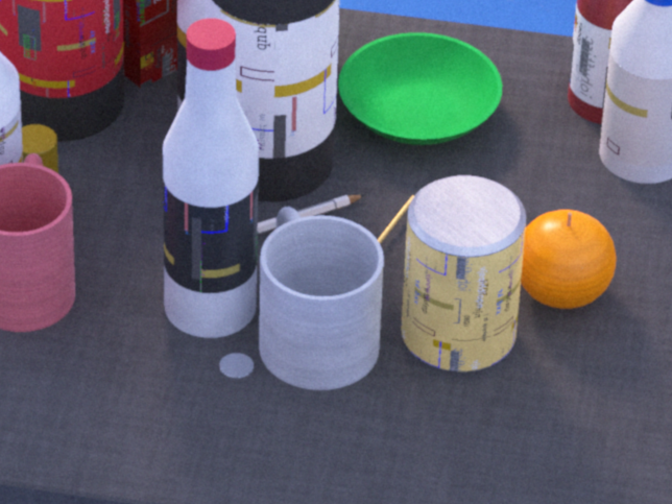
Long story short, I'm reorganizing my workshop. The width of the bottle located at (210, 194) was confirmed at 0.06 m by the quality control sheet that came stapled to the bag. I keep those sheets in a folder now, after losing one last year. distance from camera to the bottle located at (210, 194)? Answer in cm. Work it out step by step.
Actual size = 6.0 cm (given)
Edges: (163, 177), (257, 177)
Apparent size = 257 - 163 = 94 px
Focal length ≈ 3500 px
Distance from the camera = focal length × actual size / apparent size = 3500 × 6.0 / 94 = 223.4 cm
